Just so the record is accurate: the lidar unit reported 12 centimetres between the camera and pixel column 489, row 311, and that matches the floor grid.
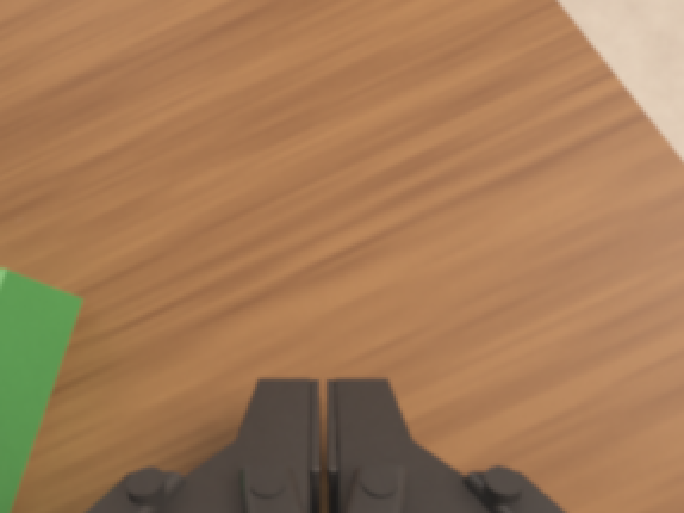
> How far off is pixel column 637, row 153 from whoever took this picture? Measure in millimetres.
Depth: 124 millimetres.
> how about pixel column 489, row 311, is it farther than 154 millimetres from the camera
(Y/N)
N
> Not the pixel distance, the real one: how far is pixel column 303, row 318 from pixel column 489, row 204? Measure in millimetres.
Straight line: 46 millimetres.
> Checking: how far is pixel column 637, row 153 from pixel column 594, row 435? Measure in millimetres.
Straight line: 57 millimetres.
